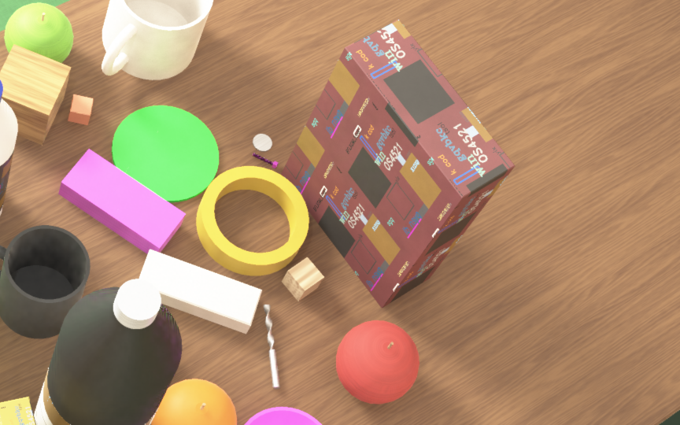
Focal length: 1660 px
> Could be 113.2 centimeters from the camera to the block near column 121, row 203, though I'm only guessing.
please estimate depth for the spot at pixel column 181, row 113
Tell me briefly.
I'd say 154.3 centimeters.
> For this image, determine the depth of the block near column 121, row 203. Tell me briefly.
I'd estimate 146.3 centimeters.
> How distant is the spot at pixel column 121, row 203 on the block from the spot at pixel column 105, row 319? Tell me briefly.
approx 34.4 centimeters
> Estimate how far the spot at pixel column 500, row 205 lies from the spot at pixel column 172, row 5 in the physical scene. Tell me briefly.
36.8 centimeters
